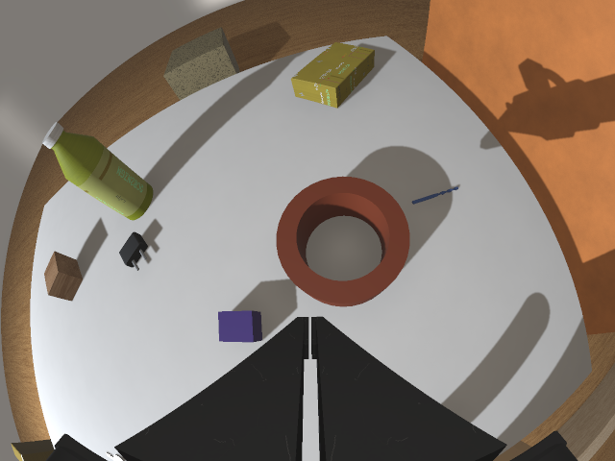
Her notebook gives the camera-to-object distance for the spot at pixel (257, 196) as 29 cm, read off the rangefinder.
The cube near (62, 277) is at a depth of 26 cm.
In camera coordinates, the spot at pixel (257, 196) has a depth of 29 cm.
